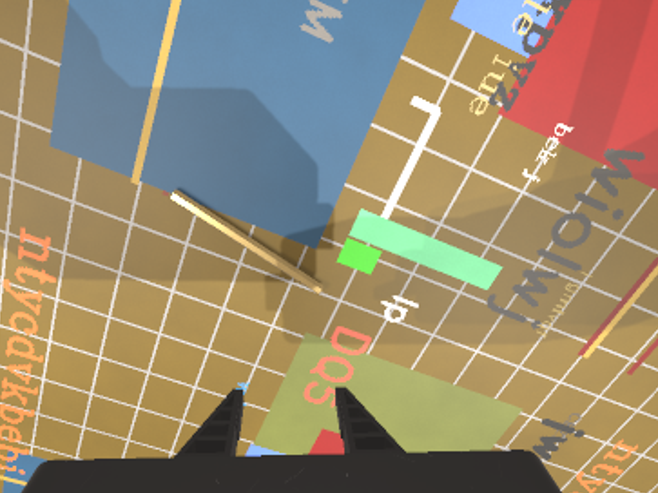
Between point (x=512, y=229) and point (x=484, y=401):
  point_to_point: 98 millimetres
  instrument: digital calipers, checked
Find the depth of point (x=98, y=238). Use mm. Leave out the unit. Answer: 207
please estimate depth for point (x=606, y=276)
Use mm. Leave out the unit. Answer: 227
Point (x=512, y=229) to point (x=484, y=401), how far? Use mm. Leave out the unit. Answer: 98
